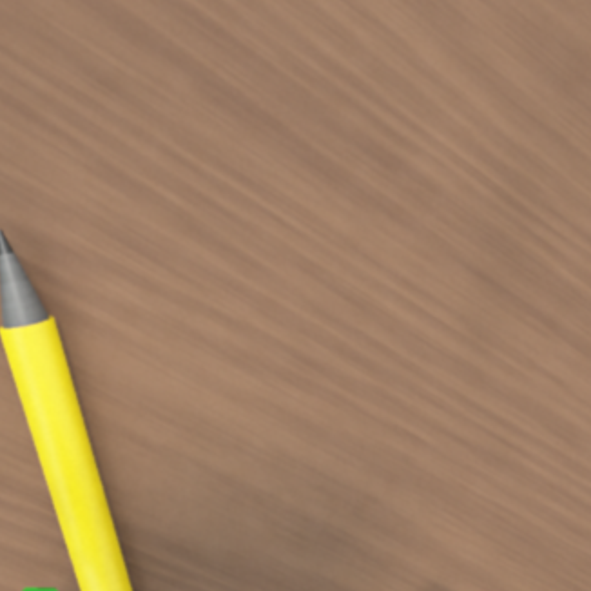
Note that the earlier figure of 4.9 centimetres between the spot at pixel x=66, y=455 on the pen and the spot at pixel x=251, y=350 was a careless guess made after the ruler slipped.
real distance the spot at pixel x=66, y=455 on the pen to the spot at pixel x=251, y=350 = 4 centimetres
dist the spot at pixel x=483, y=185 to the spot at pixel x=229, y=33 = 5.5 centimetres
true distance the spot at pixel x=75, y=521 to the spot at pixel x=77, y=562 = 1 centimetre
